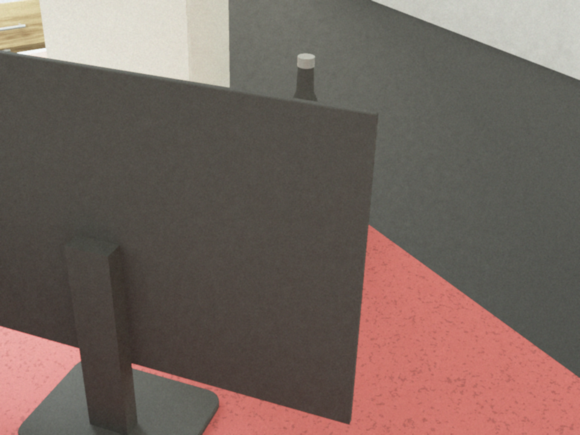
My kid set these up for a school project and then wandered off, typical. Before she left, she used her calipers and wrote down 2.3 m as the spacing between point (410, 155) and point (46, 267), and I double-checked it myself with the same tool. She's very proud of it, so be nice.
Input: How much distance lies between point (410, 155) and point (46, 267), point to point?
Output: 2.3 m
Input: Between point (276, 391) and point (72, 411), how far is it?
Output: 0.253 m
